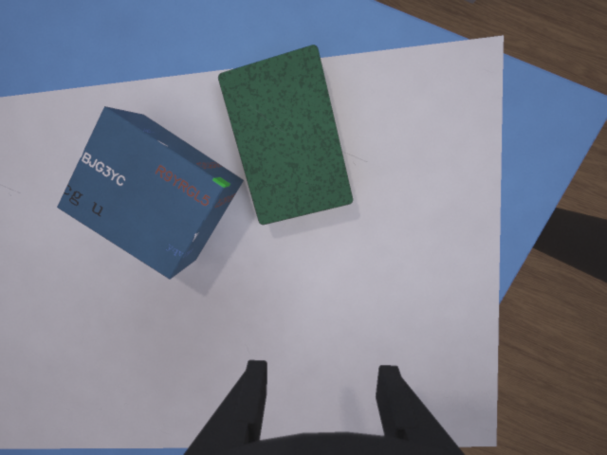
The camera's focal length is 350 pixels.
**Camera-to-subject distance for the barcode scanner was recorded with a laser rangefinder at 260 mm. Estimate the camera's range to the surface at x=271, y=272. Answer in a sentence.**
The depth of the surface at x=271, y=272 is 265 mm.

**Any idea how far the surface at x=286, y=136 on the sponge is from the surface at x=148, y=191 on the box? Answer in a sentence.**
The direct distance between the surface at x=286, y=136 on the sponge and the surface at x=148, y=191 on the box works out to 91 mm.

